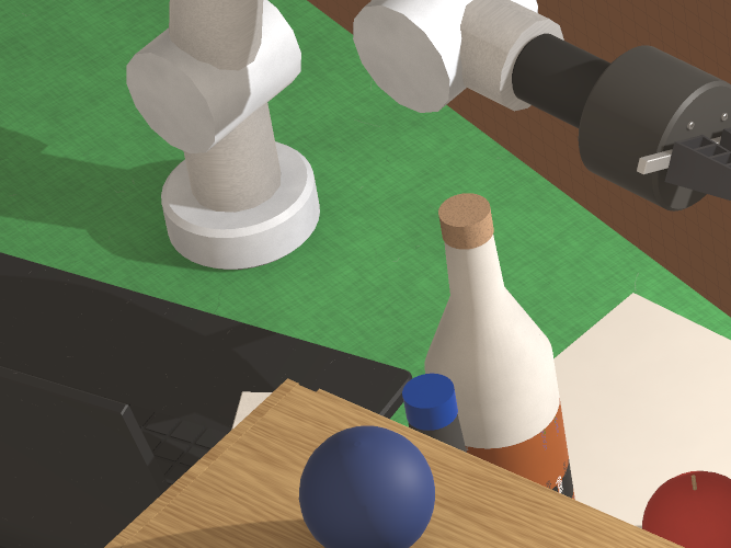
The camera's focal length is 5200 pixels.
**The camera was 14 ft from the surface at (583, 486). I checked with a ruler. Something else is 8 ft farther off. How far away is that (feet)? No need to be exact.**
22 ft.

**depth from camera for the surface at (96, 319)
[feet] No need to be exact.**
Around 15 ft.

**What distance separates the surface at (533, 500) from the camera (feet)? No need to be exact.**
Around 12 ft.

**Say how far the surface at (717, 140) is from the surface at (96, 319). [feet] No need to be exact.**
Around 2 ft.

